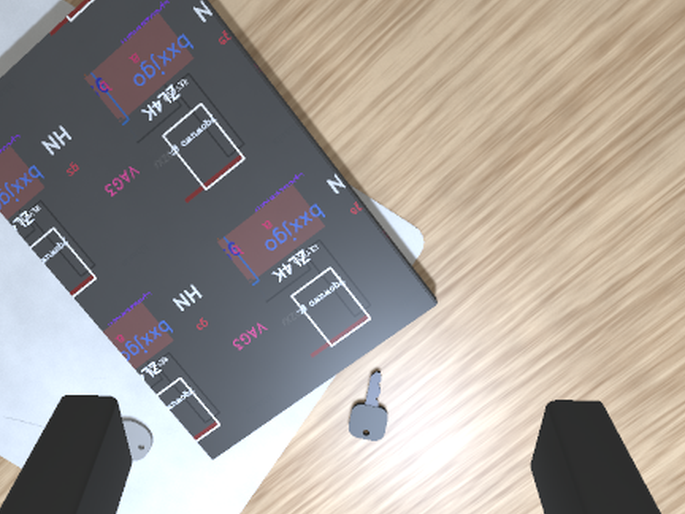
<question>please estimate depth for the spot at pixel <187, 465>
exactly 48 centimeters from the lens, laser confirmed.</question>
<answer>The camera is 48 centimeters from the spot at pixel <187, 465>.</answer>
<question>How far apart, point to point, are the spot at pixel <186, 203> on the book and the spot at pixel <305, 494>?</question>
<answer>22.7 centimeters</answer>
